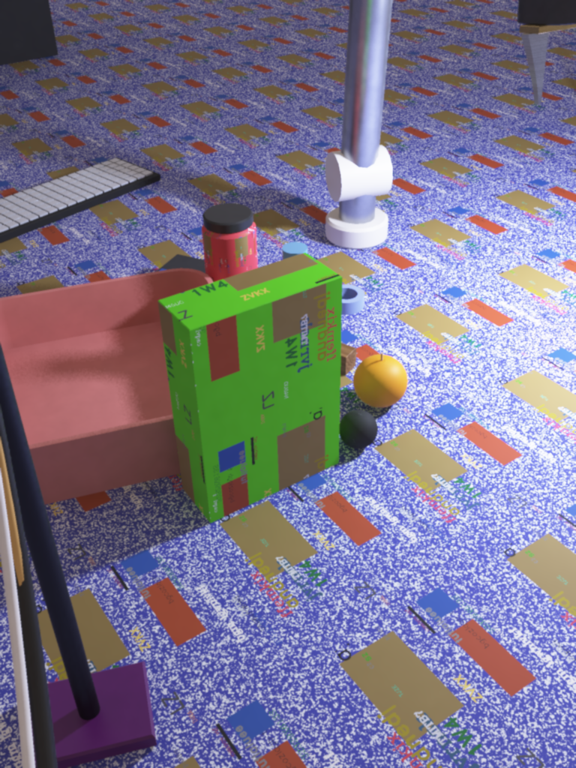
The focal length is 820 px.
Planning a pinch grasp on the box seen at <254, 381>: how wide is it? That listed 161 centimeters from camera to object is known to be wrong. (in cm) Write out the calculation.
Distance ≈ 80.0 cm
Endpoints: (171, 399), (340, 377)
Apparent span = sqrt((340 - 171)^2 + (399 - 377)^2) = 170 px
True span = distance * apparent span / focal length = 80.0 * 170 / 820 = 16.6 cm
